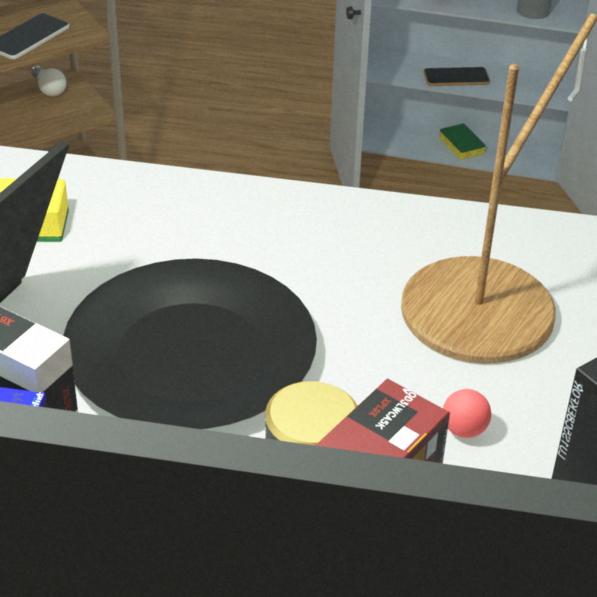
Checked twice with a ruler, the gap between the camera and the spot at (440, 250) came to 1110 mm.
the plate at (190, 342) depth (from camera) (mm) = 1008
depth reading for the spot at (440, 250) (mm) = 1110
